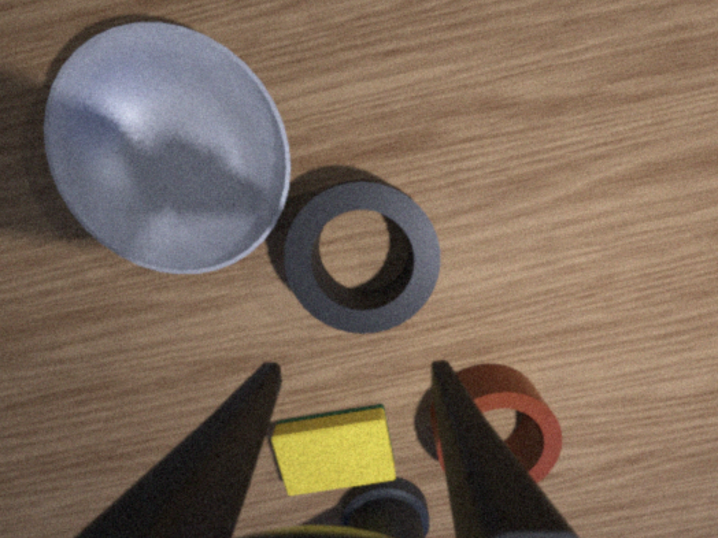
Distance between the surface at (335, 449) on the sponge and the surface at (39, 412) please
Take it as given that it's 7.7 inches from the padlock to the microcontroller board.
Roughly 11.1 inches.
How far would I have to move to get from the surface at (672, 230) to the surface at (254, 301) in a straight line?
Roughly 14.3 inches.
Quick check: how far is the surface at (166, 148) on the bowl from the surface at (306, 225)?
Roughly 5.2 inches.
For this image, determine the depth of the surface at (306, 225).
Roughly 11.2 inches.
